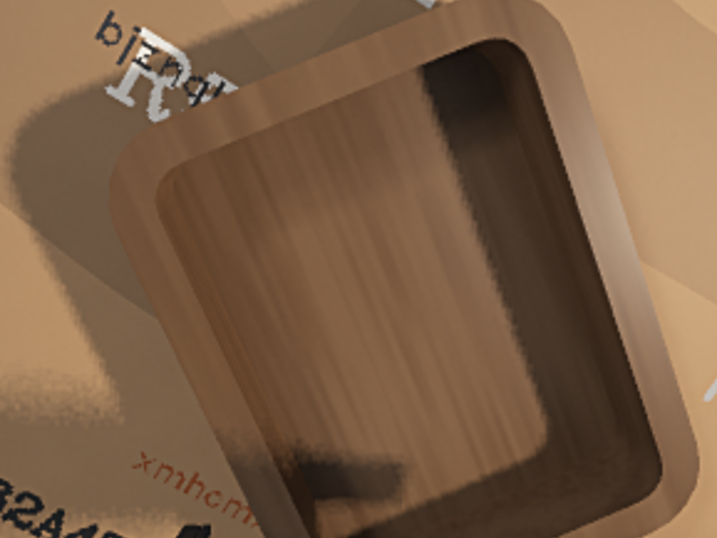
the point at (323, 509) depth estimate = 15 cm
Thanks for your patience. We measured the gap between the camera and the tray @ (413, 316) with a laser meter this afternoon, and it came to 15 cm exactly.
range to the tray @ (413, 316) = 15 cm
